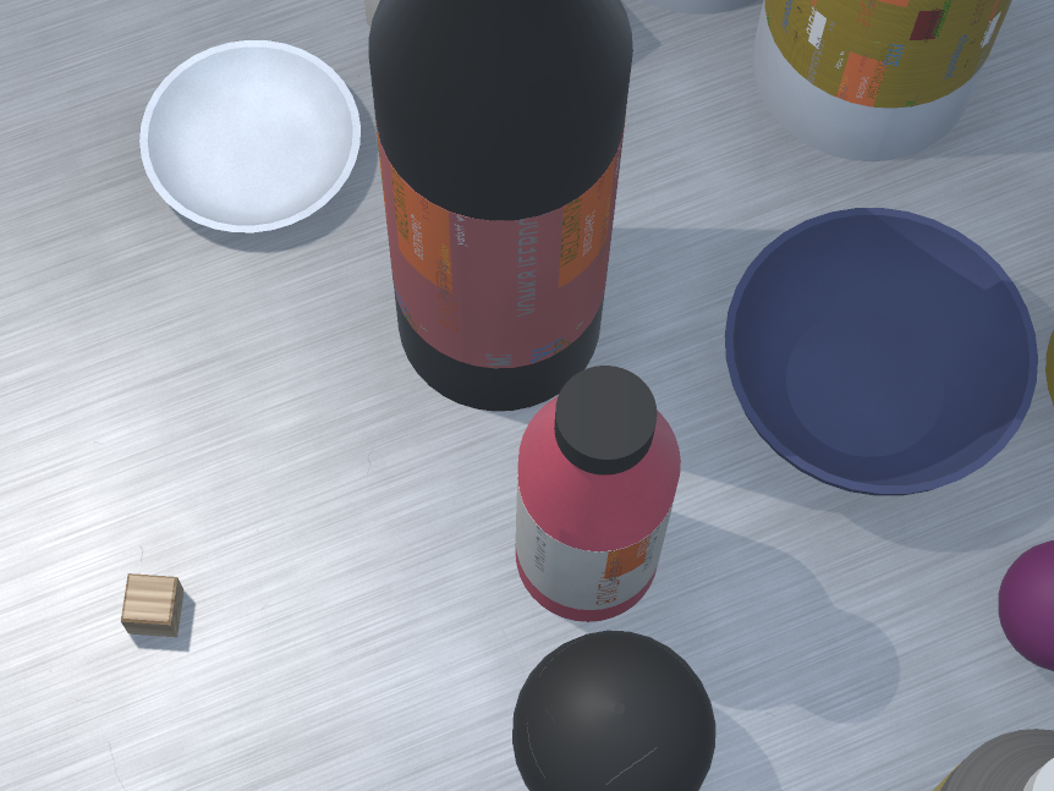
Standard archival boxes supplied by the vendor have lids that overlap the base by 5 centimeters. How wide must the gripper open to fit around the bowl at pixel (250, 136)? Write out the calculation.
Depth ≈ 75.4 cm
Edge pixels: (141, 136), (360, 136)
Size in pixels = 360 - 141 = 219 px
Focal length ≈ 1990 px
True size = depth × size in pixels / focal length = 75.4 × 219 / 1990 = 8.3 cm
